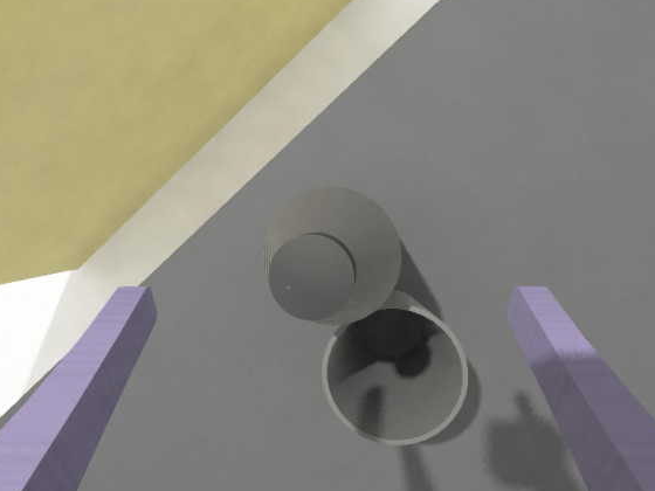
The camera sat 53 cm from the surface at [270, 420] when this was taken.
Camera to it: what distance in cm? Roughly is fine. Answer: 53 cm from the camera.
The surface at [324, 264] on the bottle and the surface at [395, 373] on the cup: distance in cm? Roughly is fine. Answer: 29 cm
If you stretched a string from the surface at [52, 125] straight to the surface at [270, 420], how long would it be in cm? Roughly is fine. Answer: It comes to 80 cm.
